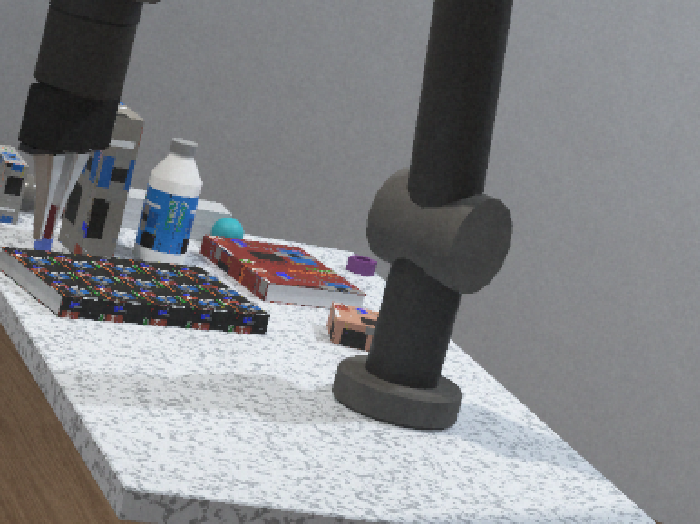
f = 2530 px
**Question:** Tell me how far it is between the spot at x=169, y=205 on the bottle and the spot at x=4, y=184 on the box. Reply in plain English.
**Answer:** Somewhere around 0.6 feet.

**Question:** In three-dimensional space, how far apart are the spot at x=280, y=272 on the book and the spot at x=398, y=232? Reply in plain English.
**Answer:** About 1.5 feet.

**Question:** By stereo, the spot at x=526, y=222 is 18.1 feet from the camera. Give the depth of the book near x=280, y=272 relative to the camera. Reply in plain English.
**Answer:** The camera is 9.3 feet from the book near x=280, y=272.

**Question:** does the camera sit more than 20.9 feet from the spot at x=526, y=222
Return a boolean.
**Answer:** False

